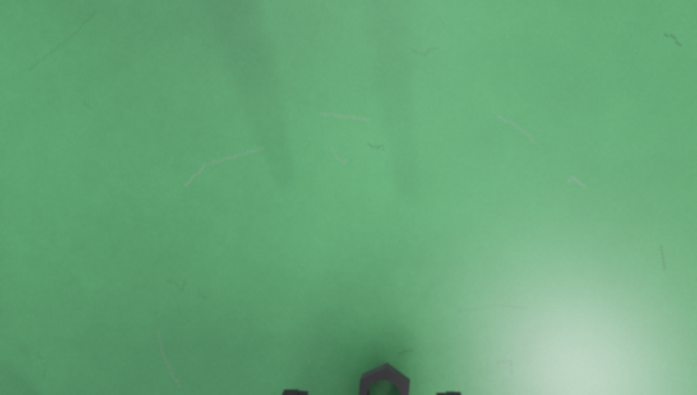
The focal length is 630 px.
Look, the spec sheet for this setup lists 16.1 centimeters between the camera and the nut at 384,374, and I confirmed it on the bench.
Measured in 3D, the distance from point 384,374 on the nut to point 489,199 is 5.3 centimeters.
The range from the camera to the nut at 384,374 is 16.1 centimeters.
